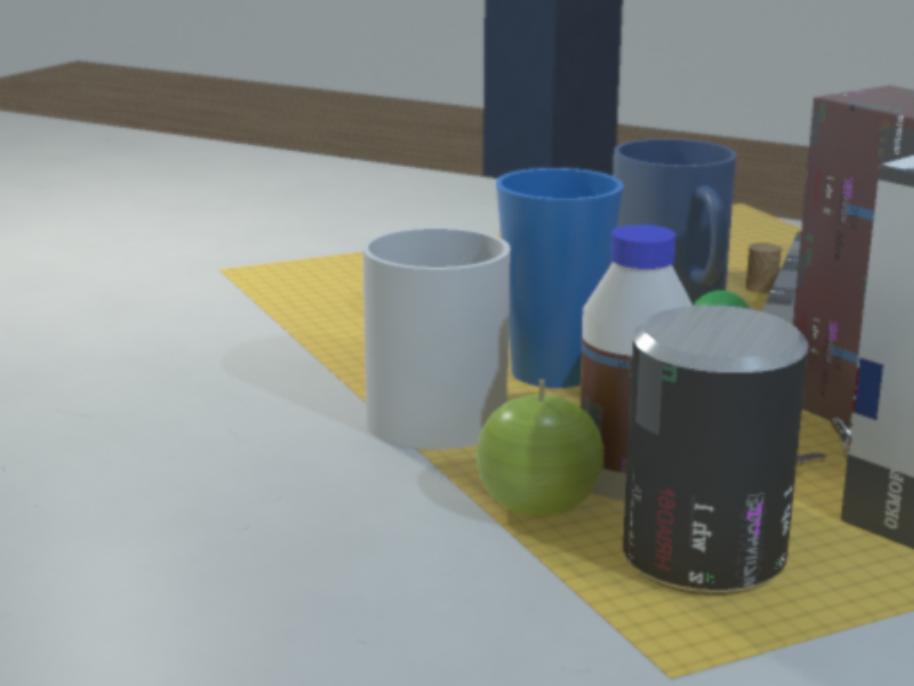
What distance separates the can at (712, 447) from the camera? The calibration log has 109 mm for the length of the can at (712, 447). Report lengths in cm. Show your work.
True span = 10.9 cm, as given
Opposite edges: (706, 595), (722, 308)
Apparent span = sqrt((722 - 706)^2 + (595 - 308)^2) = 287 px
Focal length: about 1520 px
Depth = focal length * true span / apparent span = 1520 * 10.9 / 287 = 57.7 cm
